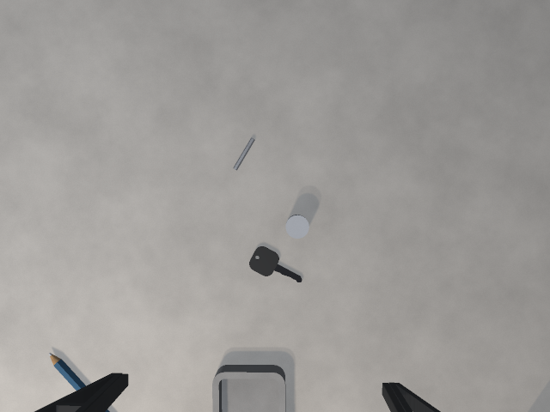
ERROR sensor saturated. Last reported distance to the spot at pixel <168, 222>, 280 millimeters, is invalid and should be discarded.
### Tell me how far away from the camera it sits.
around 416 millimeters

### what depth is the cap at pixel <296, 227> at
around 390 millimeters

